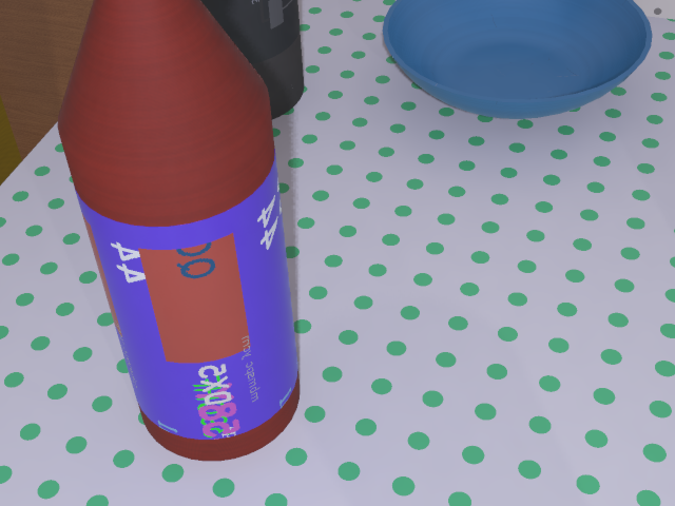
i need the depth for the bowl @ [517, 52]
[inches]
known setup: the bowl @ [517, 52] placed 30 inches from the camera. The depth is 30 inches.
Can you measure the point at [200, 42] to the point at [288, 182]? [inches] Straight line: 11.8 inches.
